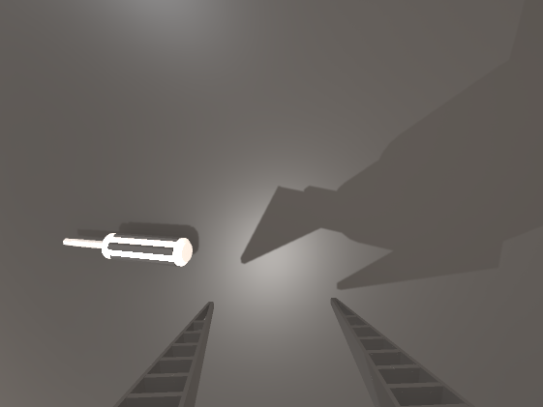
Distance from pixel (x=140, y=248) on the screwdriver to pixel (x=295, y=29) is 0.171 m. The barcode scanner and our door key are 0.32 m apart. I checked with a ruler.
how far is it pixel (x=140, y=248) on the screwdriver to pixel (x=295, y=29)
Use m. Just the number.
0.171
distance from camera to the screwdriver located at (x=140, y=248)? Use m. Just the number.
0.188
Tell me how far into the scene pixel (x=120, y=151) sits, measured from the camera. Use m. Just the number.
0.199
